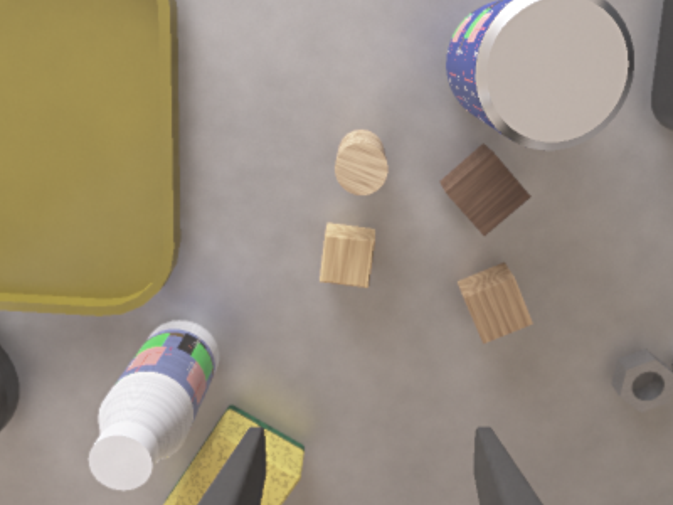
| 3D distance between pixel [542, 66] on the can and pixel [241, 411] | 0.293 m. |
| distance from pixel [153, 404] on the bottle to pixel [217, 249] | 0.114 m. |
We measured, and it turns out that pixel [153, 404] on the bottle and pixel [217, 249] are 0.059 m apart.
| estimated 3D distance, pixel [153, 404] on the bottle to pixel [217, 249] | 0.059 m. |
